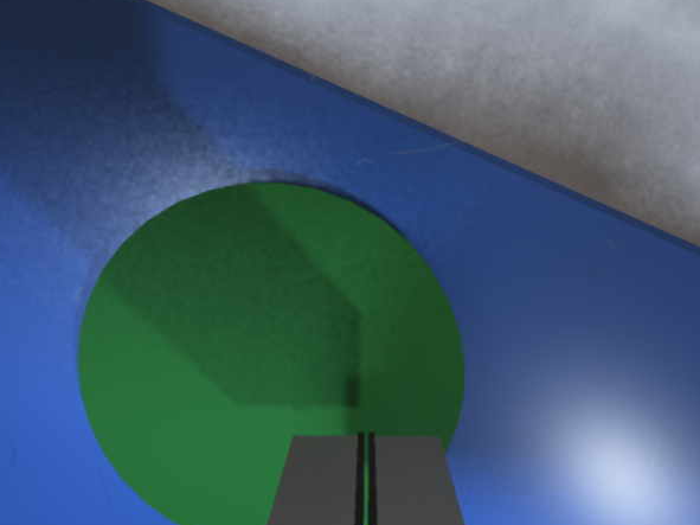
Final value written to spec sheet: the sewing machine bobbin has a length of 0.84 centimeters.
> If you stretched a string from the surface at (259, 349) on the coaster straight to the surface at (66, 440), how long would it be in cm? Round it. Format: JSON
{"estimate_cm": 6}
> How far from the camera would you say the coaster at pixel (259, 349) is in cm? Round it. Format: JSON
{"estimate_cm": 12}
